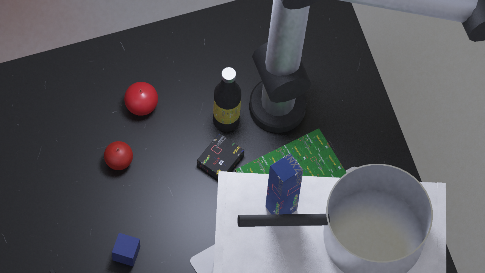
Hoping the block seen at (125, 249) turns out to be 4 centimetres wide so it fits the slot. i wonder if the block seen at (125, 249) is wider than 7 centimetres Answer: no
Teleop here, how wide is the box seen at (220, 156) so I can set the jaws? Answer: Something like 7 centimetres.
